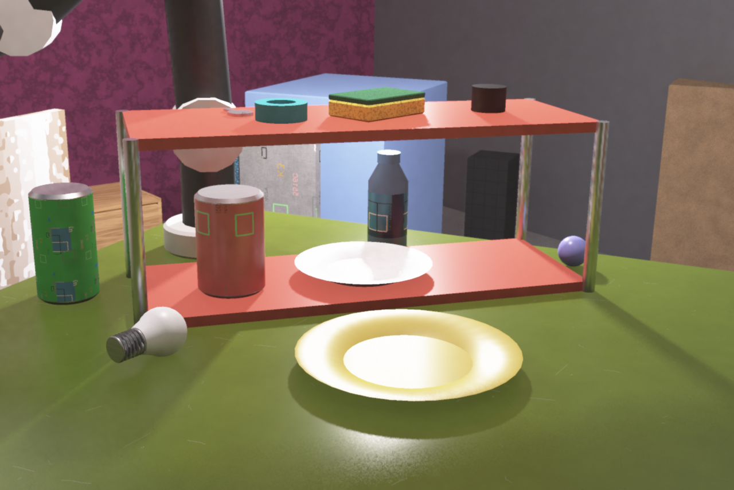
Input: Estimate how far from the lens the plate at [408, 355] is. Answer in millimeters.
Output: 878mm
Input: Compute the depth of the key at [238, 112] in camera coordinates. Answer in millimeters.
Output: 1018mm
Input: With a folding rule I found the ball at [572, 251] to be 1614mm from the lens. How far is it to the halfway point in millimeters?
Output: 807mm
